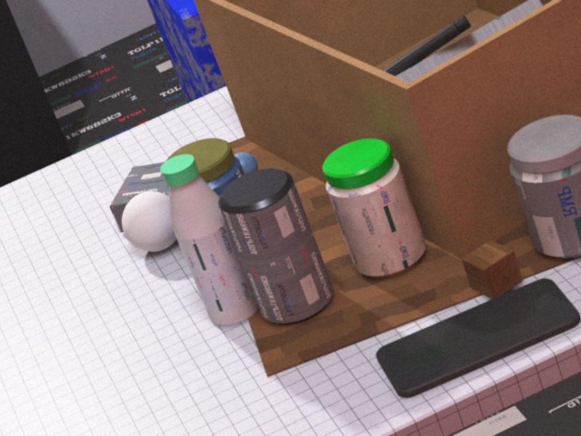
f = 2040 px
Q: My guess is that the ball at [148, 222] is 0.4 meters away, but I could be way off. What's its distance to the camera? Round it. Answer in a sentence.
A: The z-distance from the camera to the ball at [148, 222] is 1.9 meters.
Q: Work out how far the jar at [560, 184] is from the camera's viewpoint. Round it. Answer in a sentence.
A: The z-distance from the camera to the jar at [560, 184] is 1.6 meters.
